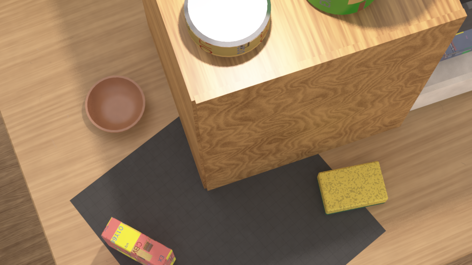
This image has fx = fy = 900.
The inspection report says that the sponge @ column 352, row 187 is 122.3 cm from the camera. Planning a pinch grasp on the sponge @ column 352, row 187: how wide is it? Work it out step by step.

Depth = 122.3 cm (from the question)
Edge pixels: (348, 167), (356, 208)
Span in the image = √((356 - 348)² + (208 - 167)²) = 42 px
True span = depth · span in the image / focal length = 122.3 · 42 / 900 = 5.7 cm
